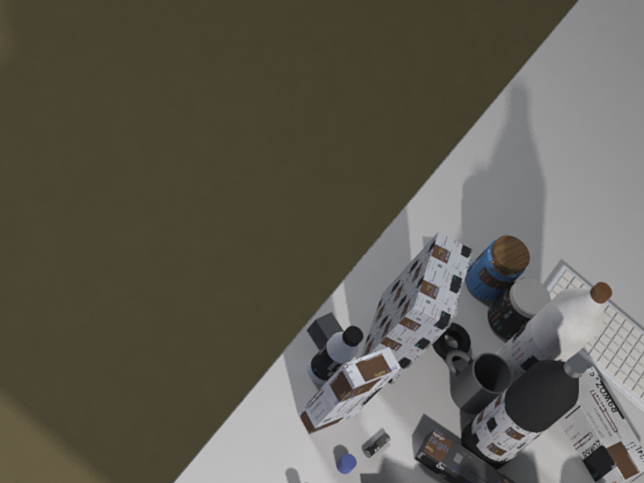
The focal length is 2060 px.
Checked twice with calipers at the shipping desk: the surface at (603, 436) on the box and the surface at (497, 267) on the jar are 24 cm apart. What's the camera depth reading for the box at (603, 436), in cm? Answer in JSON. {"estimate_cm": 247}
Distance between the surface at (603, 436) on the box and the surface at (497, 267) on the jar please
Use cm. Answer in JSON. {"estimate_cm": 24}
